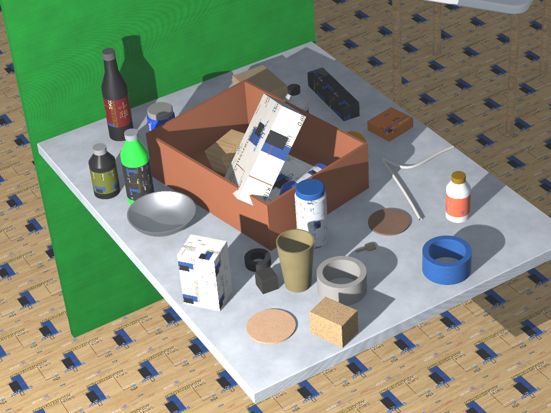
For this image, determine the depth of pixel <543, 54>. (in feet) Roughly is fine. ~14 feet
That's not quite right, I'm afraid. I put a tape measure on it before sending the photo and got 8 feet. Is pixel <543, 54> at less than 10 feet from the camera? Yep
